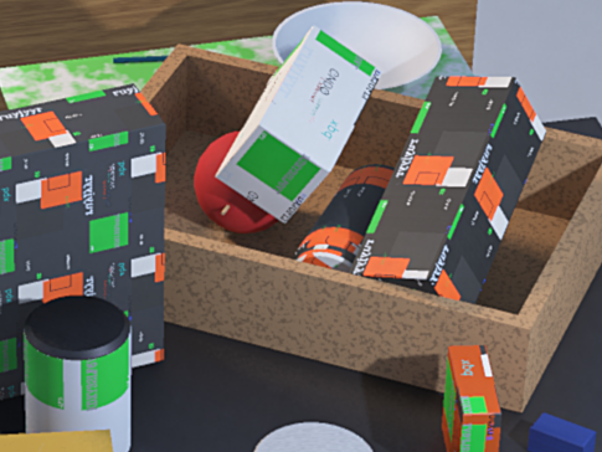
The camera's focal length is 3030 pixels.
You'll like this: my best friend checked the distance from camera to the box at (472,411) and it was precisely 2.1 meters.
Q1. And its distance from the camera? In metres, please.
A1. Depth: 2.1 meters.

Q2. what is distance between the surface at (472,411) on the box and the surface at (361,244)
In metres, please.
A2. I get 0.2 meters.

